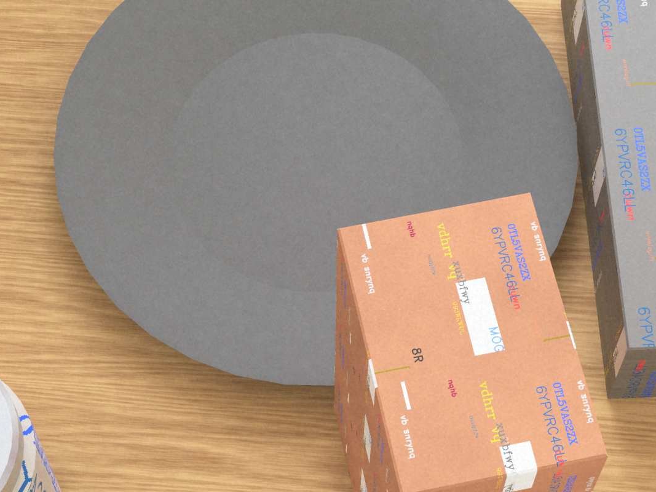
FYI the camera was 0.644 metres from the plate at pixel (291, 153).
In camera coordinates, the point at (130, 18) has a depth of 0.656 metres.
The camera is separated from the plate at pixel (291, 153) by 0.644 metres.
